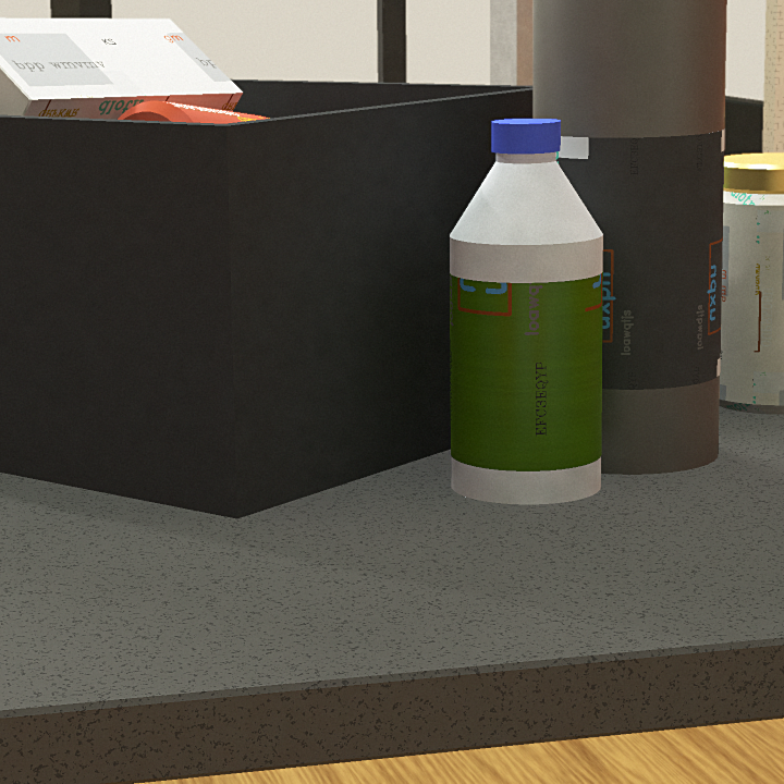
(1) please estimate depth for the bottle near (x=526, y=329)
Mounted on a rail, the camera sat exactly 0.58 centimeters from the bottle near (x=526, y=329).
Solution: I think there's been a mix-up: it looks like 92.5 centimeters, not 0.58 centimeters.
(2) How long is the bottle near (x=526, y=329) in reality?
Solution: Approx. 16.7 centimeters
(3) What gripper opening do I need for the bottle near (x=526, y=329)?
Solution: Approx. 6.6 centimeters
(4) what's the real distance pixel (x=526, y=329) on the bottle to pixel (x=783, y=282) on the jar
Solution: Approx. 22.4 centimeters
